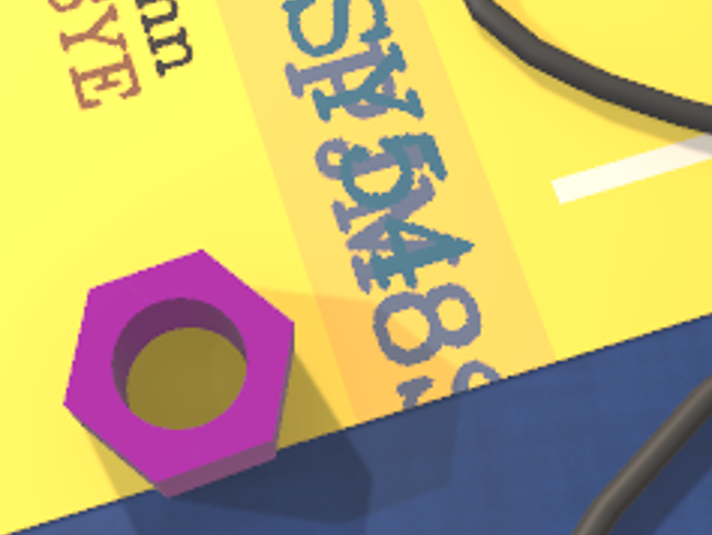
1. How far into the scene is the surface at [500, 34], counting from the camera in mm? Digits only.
266
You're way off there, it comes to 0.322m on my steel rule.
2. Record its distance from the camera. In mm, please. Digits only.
322
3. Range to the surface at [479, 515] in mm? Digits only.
289
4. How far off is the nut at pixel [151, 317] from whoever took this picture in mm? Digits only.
283
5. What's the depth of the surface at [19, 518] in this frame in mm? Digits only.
283
